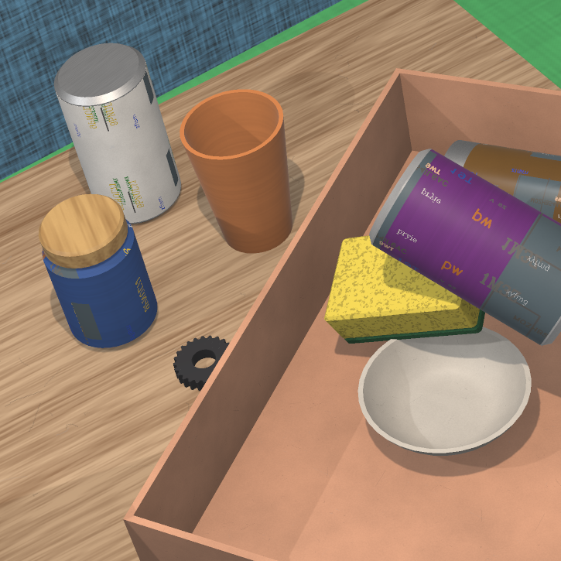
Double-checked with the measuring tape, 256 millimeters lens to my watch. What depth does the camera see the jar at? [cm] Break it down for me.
Physical span ≈ 10.6 cm
Endpoints: (72, 197), (121, 344)
Span in the image = sqrt((121 - 72)^2 + (344 - 197)^2) = 155 px
Focal length ≈ 1640 px
Depth = focal length * physical span / span in the image = 1640 * 10.6 / 155 = 112.2 cm
